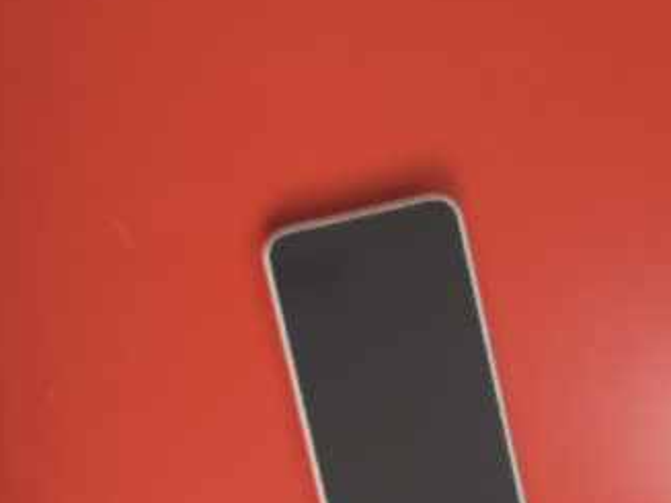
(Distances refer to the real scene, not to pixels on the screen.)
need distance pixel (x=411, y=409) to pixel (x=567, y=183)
100 millimeters
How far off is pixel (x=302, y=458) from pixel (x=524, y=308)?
99 millimeters
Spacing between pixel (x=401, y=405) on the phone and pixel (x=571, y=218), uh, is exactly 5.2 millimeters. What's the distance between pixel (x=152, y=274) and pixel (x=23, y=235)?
50 millimeters
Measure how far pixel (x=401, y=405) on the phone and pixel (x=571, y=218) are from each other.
5.2 millimeters can't be right. It looks like about 92 millimeters.
